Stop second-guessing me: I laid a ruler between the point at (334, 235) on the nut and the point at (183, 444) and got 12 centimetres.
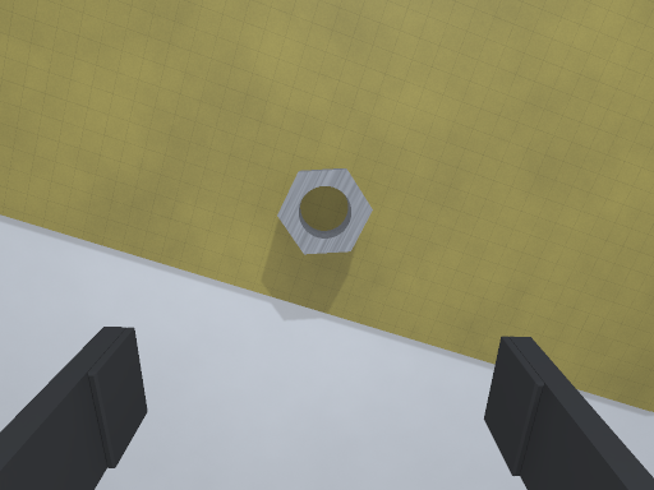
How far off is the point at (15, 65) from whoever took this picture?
14.2 centimetres
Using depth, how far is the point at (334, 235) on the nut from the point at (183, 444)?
12 centimetres
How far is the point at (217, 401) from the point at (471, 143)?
15.1 centimetres
